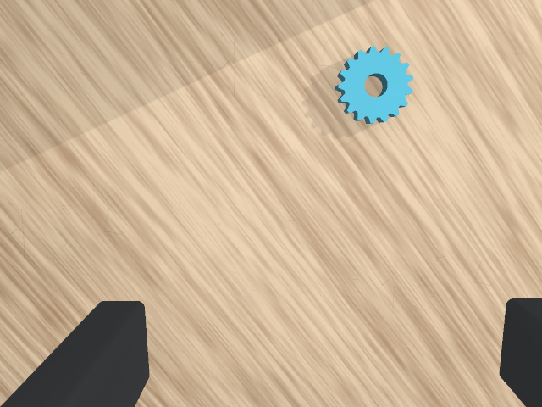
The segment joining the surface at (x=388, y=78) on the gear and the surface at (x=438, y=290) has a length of 13.4 cm.
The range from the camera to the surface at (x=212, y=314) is 27.9 cm.
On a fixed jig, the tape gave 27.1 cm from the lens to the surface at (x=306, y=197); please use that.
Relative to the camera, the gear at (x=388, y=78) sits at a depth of 24.8 cm.
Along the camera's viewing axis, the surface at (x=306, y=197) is 27.1 cm out.
